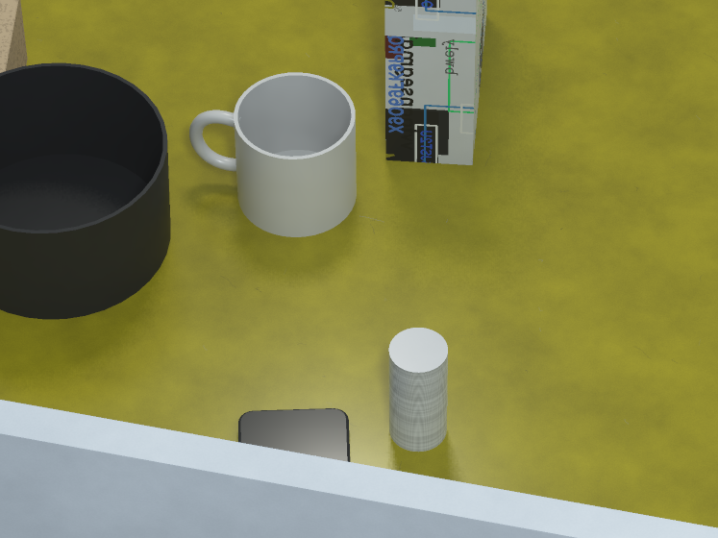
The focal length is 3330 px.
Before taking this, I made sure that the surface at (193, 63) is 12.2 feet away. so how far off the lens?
12.2 feet
